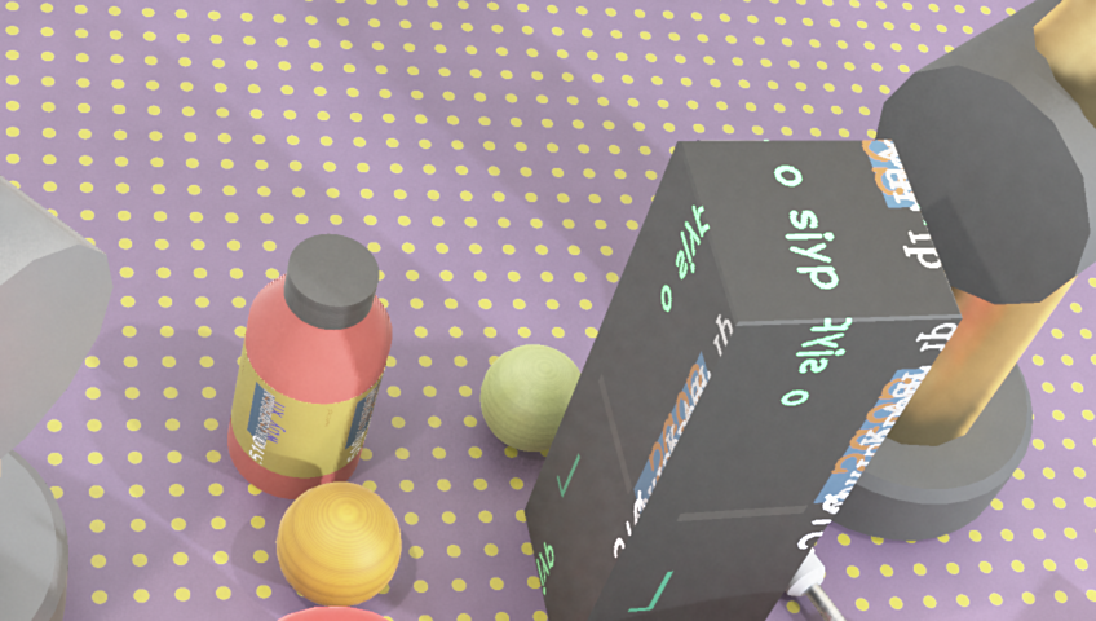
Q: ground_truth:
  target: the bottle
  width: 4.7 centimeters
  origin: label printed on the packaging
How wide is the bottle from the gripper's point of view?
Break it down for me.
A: Actual span = 4.7 cm (from the question)
So the width is 4.7 cm.
